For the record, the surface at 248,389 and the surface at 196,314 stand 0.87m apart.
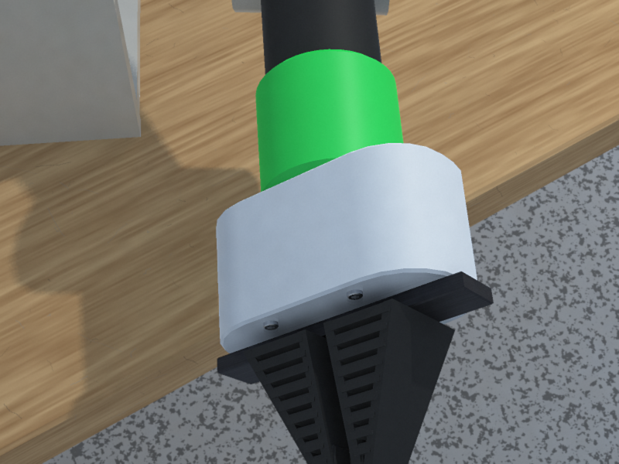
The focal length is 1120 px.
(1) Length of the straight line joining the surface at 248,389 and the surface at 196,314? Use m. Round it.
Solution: 0.87m
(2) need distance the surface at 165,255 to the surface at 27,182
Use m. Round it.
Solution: About 0.08m
